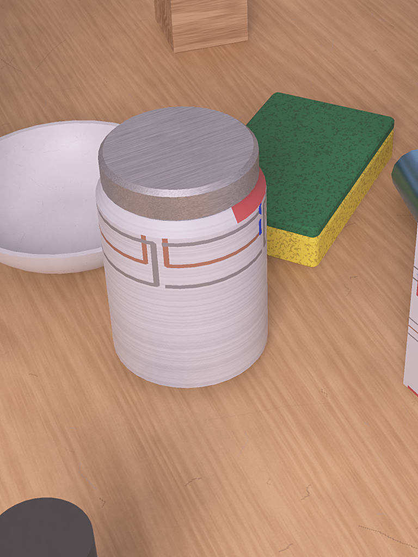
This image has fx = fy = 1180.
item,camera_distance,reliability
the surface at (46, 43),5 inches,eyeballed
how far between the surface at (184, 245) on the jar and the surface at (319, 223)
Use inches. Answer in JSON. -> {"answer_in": 4.9}
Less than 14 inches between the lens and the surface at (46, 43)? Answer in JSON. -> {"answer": false}
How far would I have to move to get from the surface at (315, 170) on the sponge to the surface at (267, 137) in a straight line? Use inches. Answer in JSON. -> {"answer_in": 1.6}
